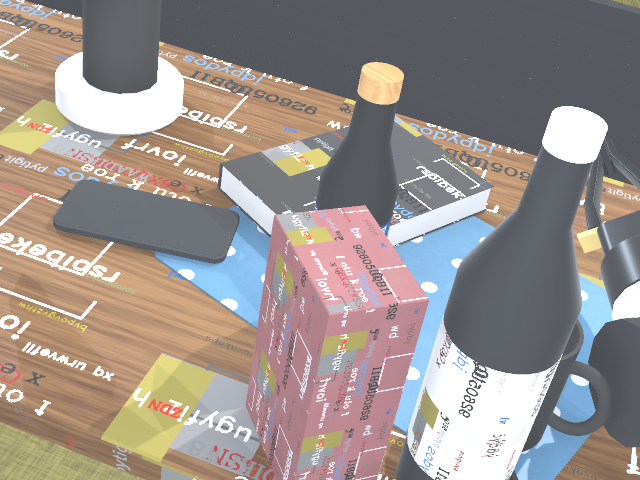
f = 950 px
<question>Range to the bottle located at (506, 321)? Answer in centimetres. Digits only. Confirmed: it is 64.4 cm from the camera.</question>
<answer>64.4</answer>
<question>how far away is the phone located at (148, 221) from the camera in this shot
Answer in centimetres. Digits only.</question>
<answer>102</answer>
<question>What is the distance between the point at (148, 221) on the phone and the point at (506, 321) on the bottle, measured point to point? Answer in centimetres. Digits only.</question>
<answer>49.2</answer>
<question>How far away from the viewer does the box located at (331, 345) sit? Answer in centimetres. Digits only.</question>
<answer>66.2</answer>
